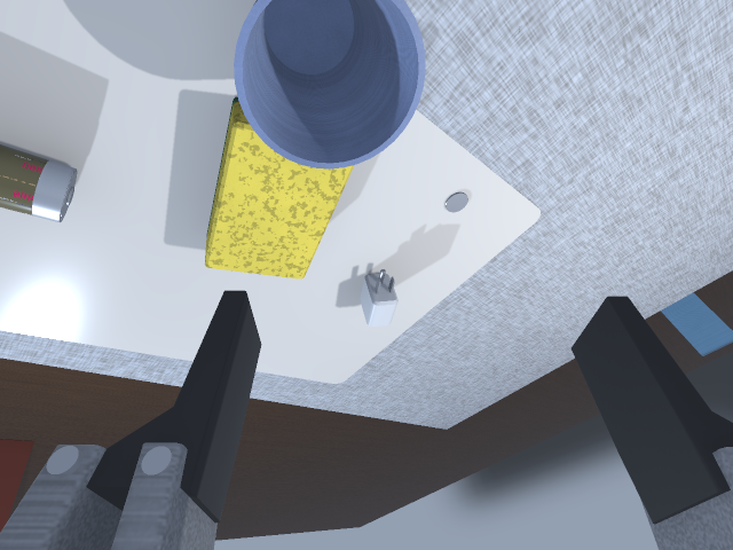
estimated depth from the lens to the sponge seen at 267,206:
0.241 meters
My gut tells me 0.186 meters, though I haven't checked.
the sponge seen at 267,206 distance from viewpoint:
0.241 meters
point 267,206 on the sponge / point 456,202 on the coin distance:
0.158 meters
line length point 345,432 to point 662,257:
2.576 meters
